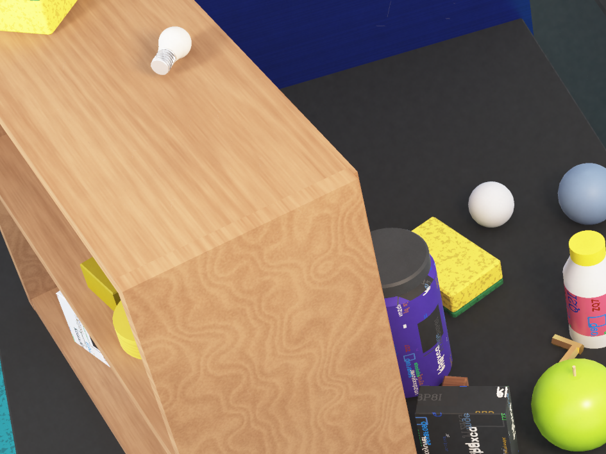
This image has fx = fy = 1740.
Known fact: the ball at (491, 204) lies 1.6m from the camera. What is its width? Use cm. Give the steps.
Depth ≈ 160.0 cm, as given
Edge pixels: (475, 220), (506, 188)
Span in pixels = √((506 - 475)² + (220 - 188)²) = 45 px
Physical span = depth × span in pixels / focal length = 160.0 × 45 / 1740 = 4.1 cm
